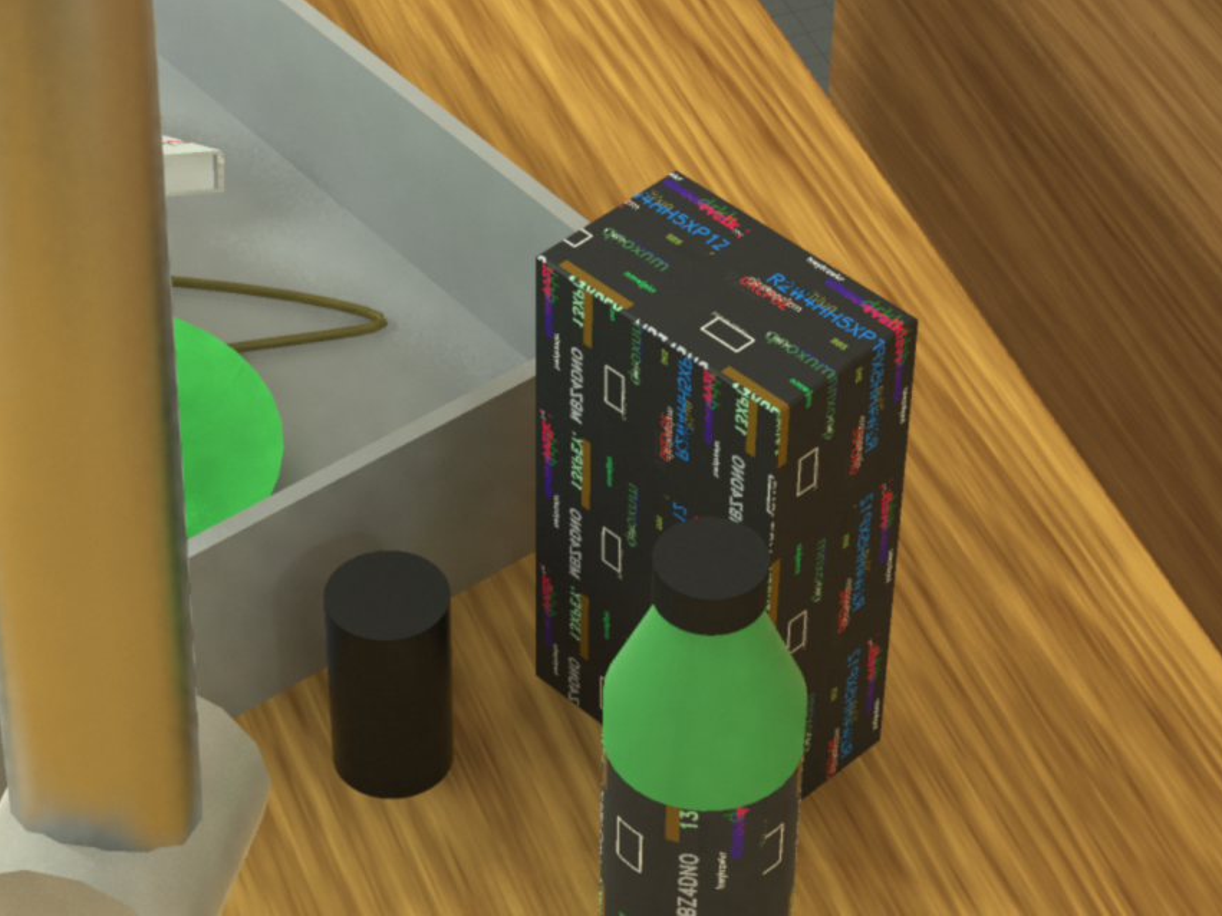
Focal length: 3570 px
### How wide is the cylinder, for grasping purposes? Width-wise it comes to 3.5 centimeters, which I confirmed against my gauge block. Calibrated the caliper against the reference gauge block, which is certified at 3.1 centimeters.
3.5 centimeters

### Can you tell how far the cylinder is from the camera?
100.2 centimeters

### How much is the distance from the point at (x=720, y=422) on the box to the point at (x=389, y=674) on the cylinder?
13.1 centimeters

